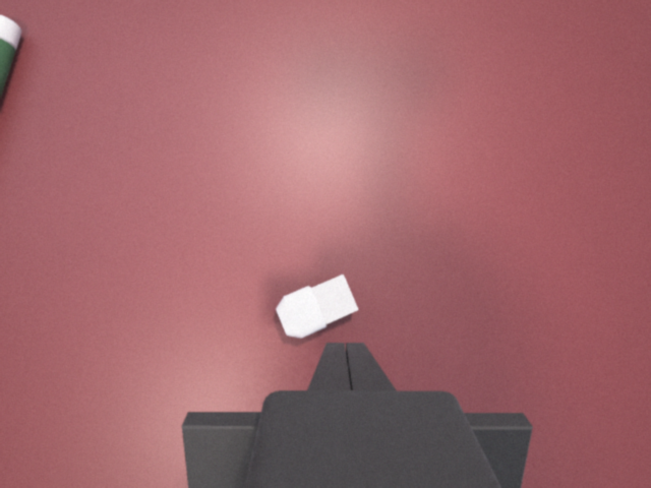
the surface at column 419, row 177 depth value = 0.228 m
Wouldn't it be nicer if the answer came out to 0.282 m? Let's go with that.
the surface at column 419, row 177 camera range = 0.228 m
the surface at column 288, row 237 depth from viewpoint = 0.214 m
